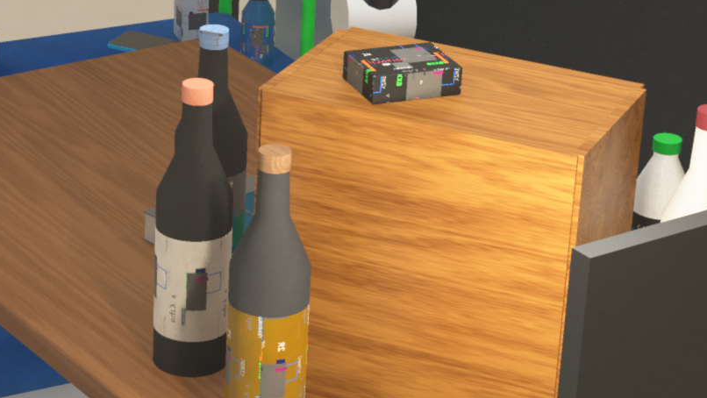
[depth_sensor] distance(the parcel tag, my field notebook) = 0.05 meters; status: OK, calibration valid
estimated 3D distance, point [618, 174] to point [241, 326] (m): 0.38
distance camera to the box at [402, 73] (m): 2.23
